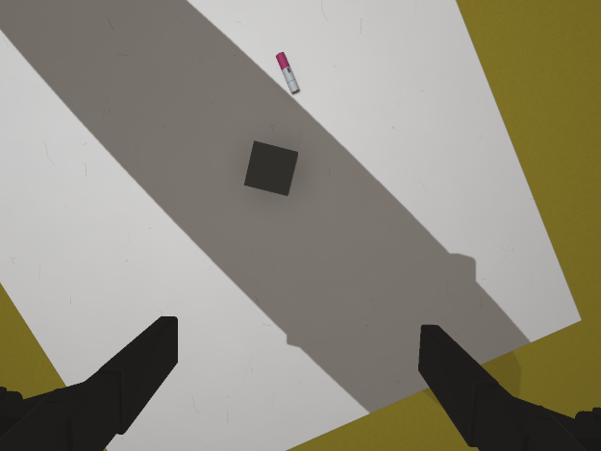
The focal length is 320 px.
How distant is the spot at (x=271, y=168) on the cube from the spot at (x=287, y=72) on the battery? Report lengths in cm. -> 11.5 centimeters.
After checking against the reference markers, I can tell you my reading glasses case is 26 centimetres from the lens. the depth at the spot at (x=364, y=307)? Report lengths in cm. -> 41.1 centimeters.
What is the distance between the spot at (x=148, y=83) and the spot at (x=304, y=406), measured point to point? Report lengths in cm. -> 44.6 centimeters.
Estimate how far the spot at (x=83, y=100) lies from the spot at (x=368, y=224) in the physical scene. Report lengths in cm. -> 36.7 centimeters.
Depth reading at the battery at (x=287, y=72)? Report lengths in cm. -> 36.2 centimeters.
